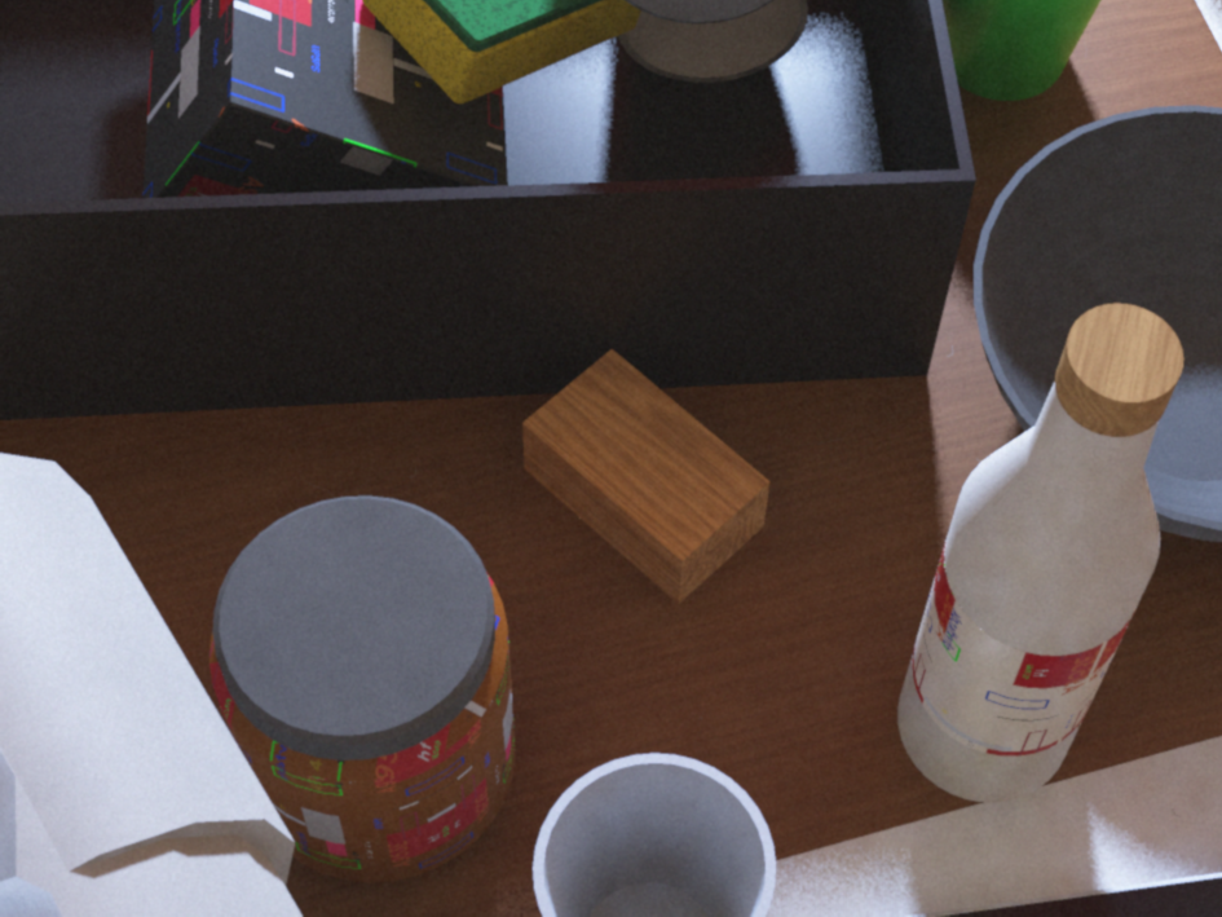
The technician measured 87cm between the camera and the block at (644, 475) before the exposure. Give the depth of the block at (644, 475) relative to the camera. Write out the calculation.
Distance from the camera = 87.0 cm, as given
Answer: 87.0 cm
